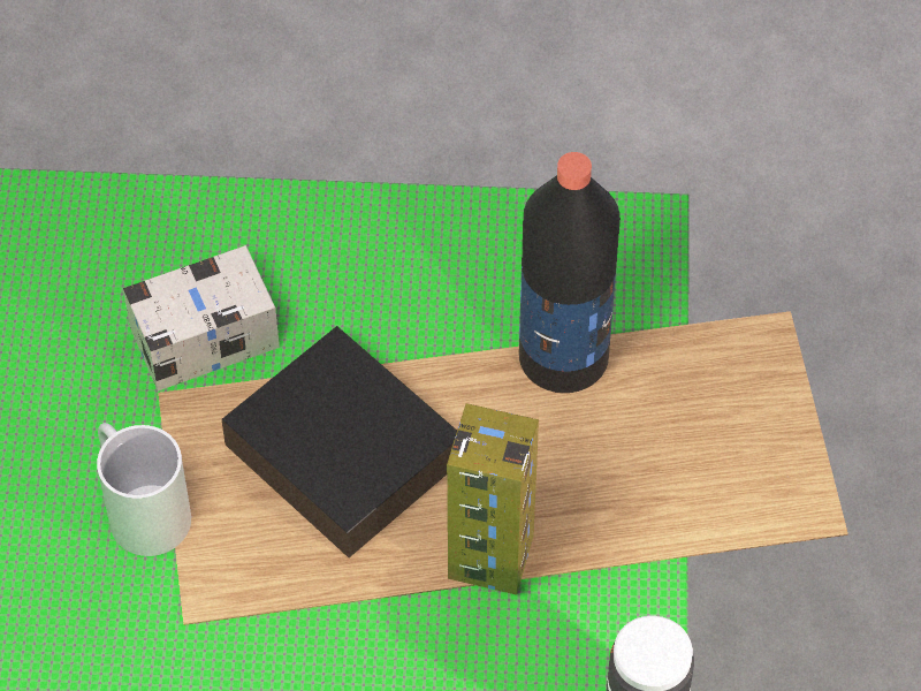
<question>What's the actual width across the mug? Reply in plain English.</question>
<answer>The physical width of the mug comes out to 0.07 m.</answer>
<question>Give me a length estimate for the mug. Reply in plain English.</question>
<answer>Along its longest axis, the mug measures 0.13 m.</answer>
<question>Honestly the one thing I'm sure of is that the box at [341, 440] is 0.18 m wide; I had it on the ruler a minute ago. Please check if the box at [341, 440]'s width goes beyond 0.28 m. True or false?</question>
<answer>false</answer>
